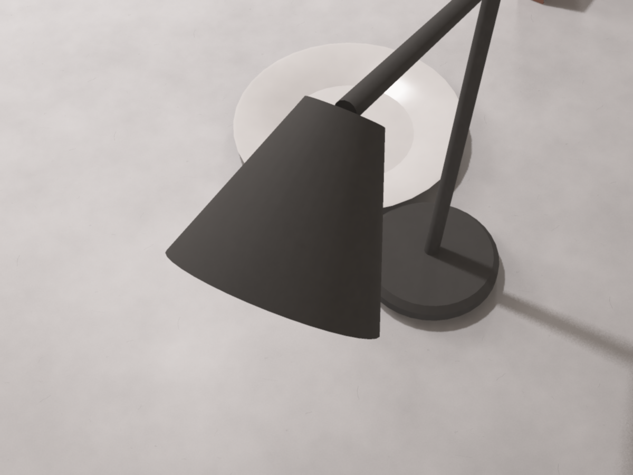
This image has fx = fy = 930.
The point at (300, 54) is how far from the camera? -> 34.5 inches
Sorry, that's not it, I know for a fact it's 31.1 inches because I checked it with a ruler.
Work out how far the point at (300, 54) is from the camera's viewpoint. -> 31.1 inches
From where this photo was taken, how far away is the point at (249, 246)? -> 13.8 inches
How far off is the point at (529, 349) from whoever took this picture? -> 24.8 inches
